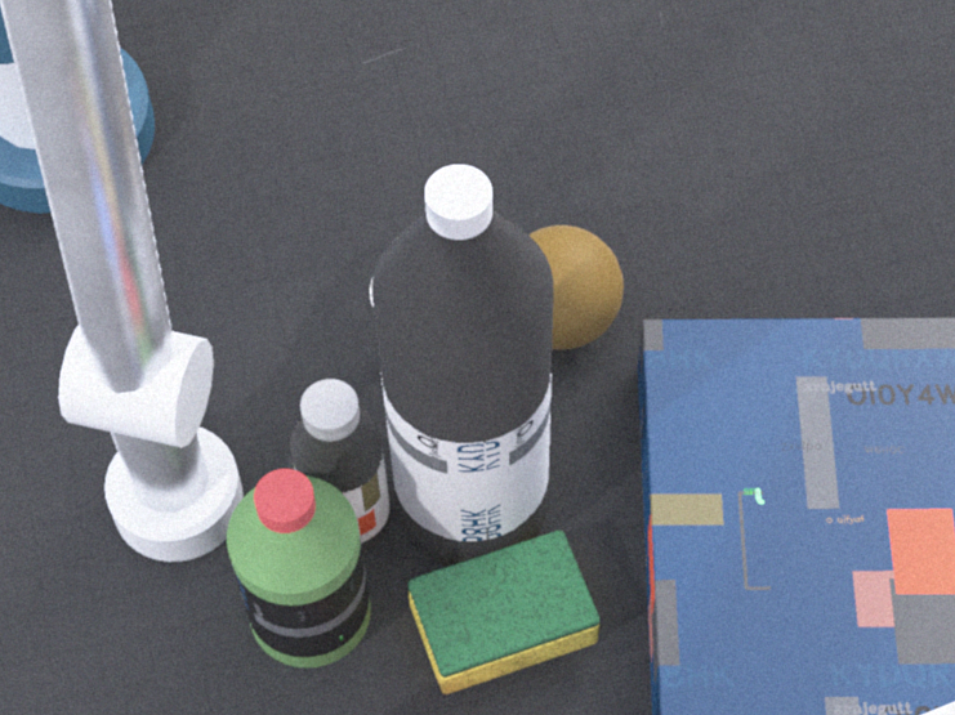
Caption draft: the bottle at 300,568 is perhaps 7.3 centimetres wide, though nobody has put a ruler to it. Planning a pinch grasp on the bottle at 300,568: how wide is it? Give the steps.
Distance ≈ 101.8 cm
Edges: (238, 580), (362, 555)
Size in pixels = sqrt((362 - 238)^2 + (580 - 555)^2) = 126 px
Focal length ≈ 1970 px
True size = distance * size in pixels / focal length = 101.8 * 126 / 1970 = 6.5 cm
